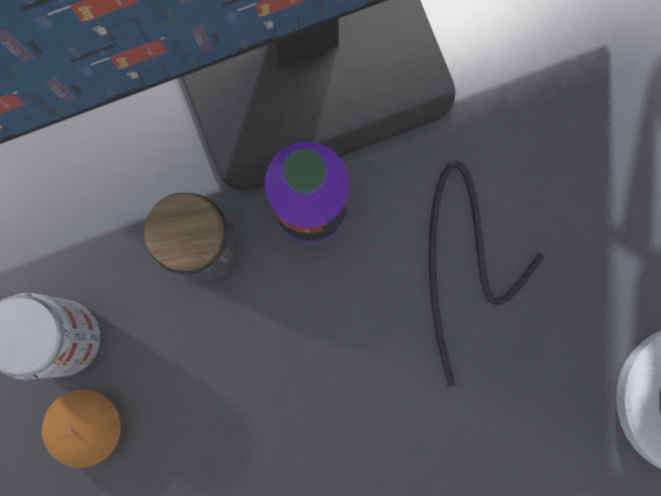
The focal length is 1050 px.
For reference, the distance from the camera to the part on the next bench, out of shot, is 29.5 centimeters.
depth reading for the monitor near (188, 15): 67.8 centimeters
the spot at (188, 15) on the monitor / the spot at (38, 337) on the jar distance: 26.6 centimeters
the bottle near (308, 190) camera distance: 72.2 centimeters
